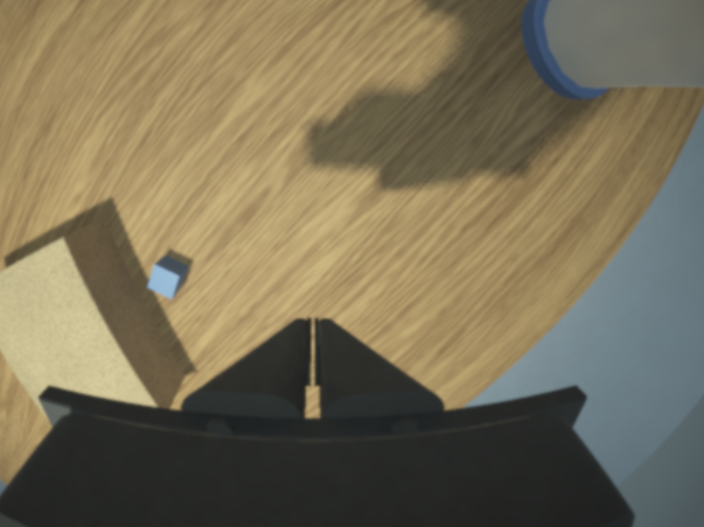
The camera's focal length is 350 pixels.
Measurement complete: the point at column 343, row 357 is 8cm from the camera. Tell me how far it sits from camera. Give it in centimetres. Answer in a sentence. Seen from the camera, the point at column 343, row 357 lies at a depth of 8cm.
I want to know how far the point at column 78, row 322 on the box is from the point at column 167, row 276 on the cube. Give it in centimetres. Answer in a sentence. Between the point at column 78, row 322 on the box and the point at column 167, row 276 on the cube, the distance is 7.3cm.
